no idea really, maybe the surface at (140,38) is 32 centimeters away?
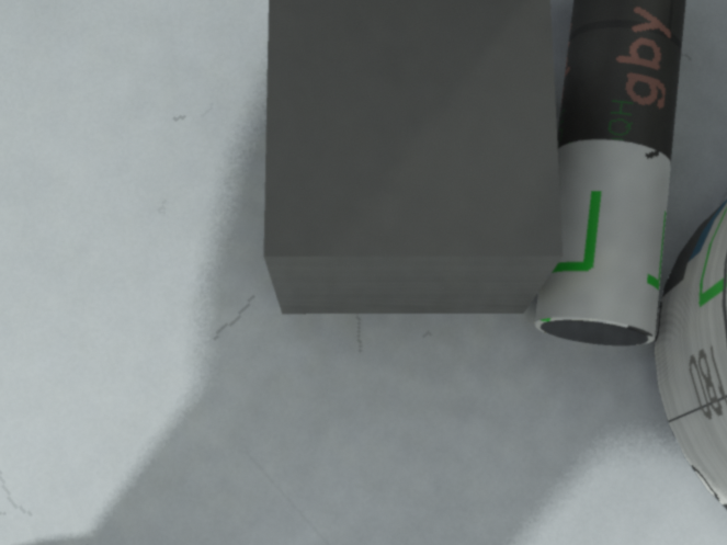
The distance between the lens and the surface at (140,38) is 24 centimeters.
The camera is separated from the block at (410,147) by 19 centimeters.
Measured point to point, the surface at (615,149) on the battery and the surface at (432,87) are 4 centimeters apart.
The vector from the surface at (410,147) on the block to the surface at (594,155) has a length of 4 centimeters.
